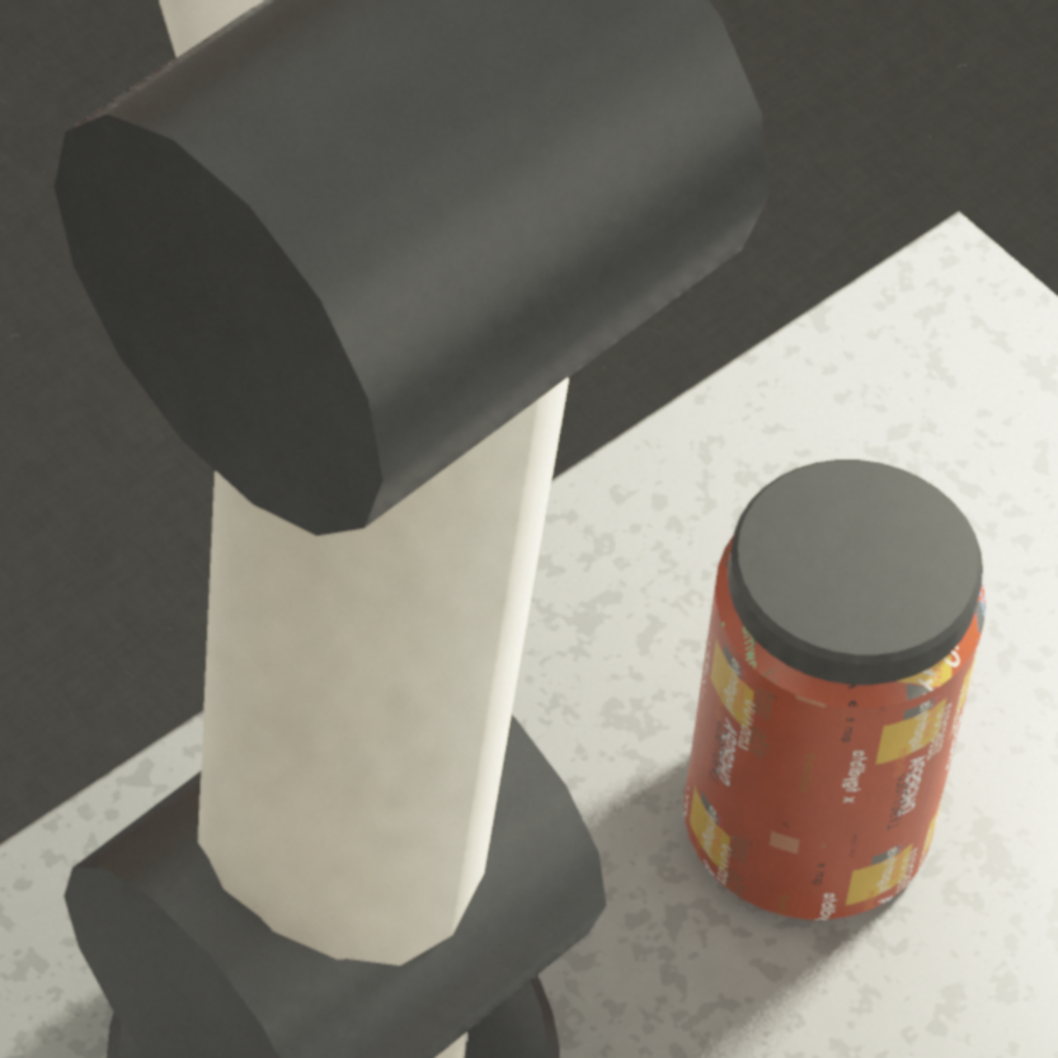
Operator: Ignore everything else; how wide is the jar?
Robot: ~7.7 cm
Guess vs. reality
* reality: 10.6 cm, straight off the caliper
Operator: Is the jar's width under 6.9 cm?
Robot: no
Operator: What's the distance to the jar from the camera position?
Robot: ~162.8 cm
